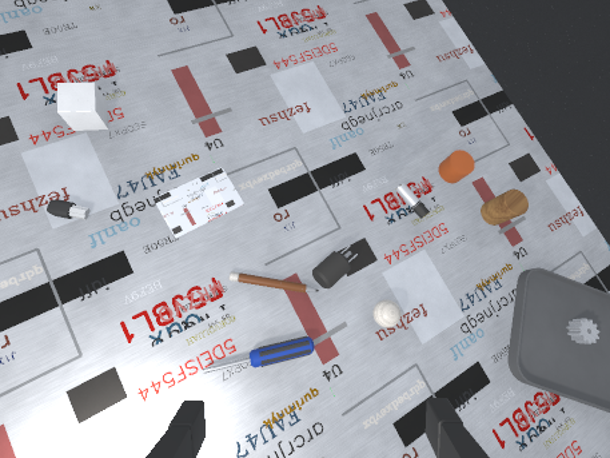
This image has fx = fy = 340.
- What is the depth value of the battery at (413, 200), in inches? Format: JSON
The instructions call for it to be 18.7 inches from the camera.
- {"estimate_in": 16.7}
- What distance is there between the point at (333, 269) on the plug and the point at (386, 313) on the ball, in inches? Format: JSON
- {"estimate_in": 3}
